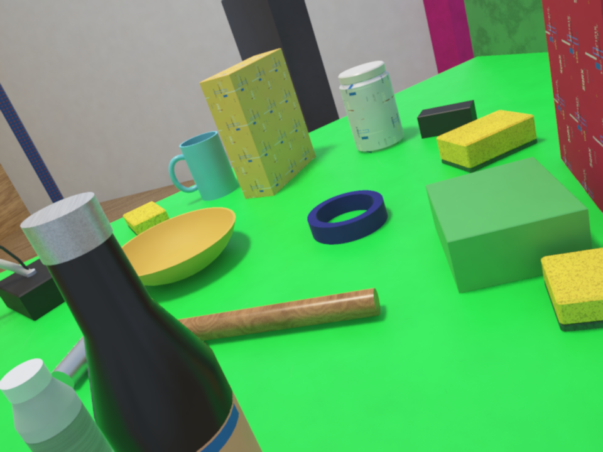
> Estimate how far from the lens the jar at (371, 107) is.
~841 millimeters.
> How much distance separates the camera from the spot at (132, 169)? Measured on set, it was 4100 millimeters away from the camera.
4100 millimeters.
